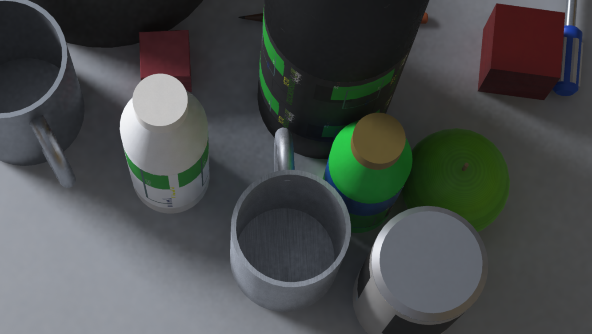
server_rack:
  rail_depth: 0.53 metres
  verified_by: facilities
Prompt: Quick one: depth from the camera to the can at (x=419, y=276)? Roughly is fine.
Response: 0.74 metres

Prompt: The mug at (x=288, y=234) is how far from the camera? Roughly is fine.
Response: 0.87 metres

